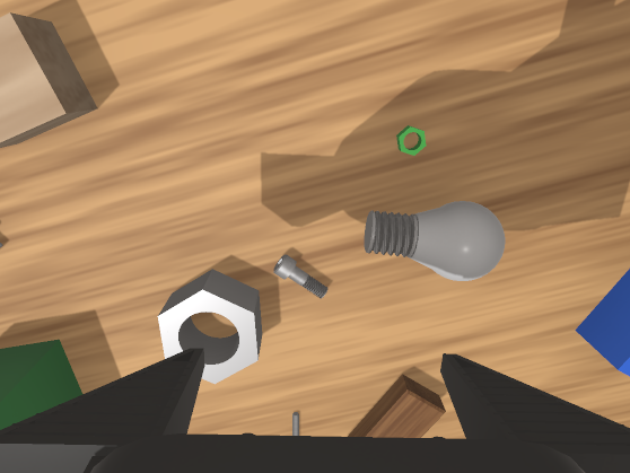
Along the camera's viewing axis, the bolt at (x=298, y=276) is 19 cm out.
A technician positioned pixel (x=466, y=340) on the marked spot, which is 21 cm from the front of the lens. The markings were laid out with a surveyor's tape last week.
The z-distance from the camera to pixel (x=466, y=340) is 21 cm.
